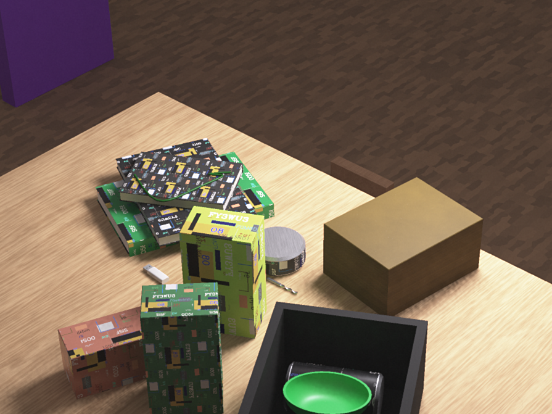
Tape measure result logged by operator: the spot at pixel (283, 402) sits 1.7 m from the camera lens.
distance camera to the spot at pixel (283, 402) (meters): 1.7
